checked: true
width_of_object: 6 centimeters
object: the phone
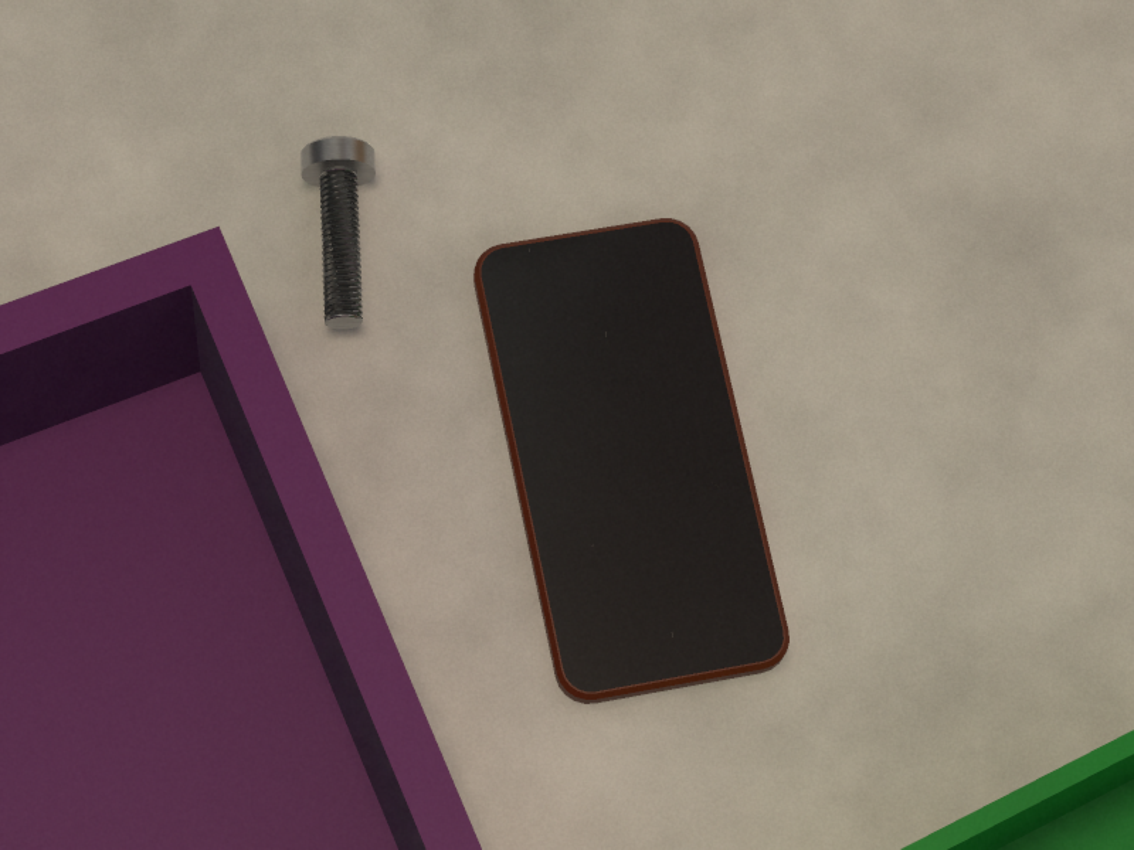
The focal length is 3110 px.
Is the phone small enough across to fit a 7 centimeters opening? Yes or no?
yes

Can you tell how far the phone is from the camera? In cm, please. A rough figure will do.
79 centimeters

